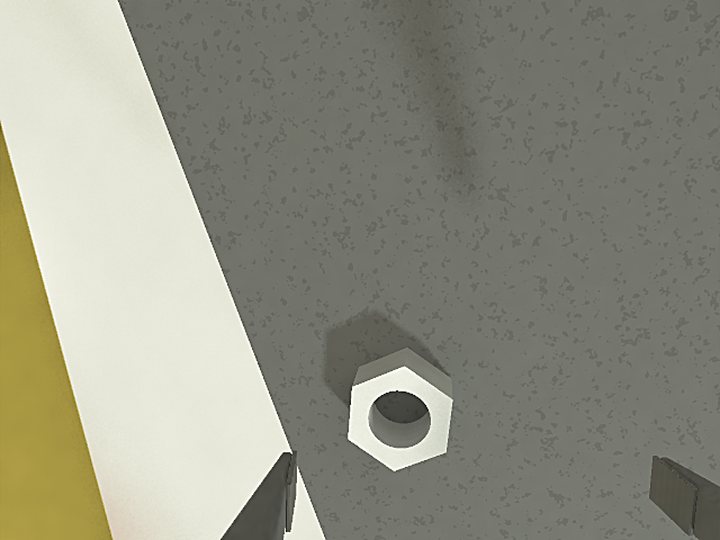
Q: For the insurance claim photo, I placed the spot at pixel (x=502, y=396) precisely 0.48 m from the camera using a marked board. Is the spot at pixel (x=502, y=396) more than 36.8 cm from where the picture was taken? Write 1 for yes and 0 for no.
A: 1
